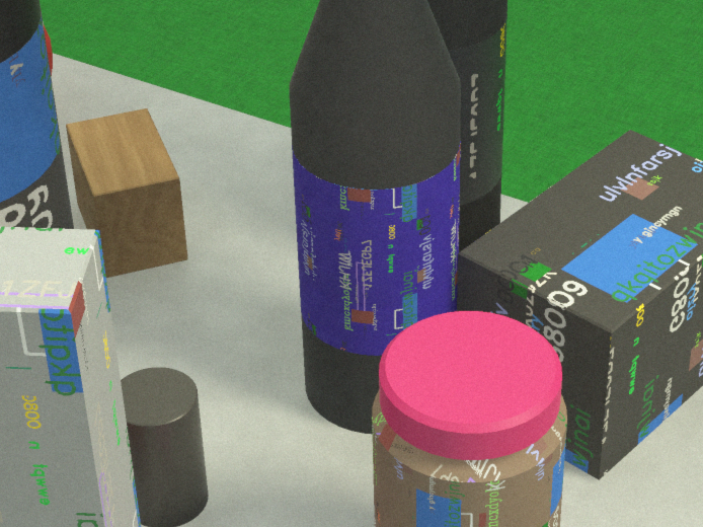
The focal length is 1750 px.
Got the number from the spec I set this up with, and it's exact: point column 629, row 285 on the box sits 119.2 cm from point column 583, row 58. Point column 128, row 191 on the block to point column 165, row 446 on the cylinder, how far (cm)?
11.2 cm
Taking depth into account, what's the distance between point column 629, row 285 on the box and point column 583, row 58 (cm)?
119.2 cm
